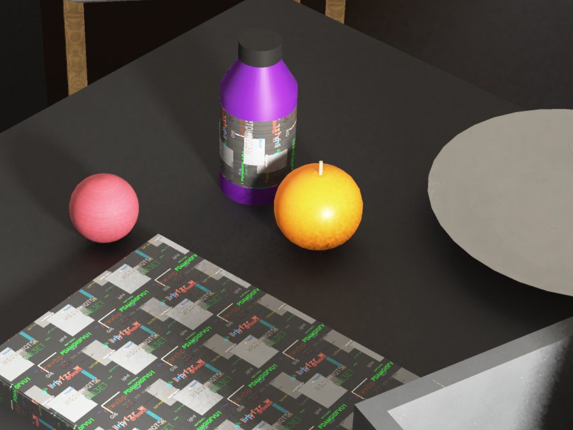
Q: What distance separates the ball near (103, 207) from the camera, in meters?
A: 1.064 meters
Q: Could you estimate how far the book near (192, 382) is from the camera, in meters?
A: 0.962 meters
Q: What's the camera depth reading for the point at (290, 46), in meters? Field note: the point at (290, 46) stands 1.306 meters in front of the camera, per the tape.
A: 1.306 meters
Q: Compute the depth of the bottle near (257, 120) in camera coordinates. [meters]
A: 1.09 meters
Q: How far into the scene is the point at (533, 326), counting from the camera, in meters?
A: 1.045 meters
